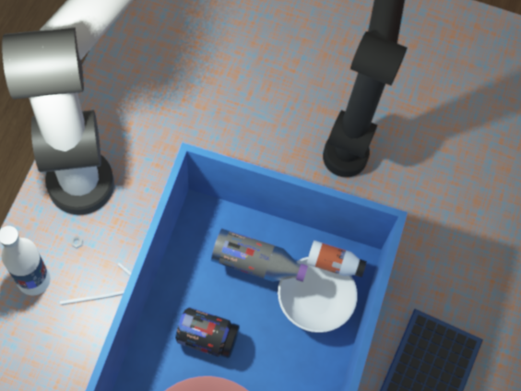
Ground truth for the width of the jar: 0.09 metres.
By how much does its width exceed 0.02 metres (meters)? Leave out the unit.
0.07
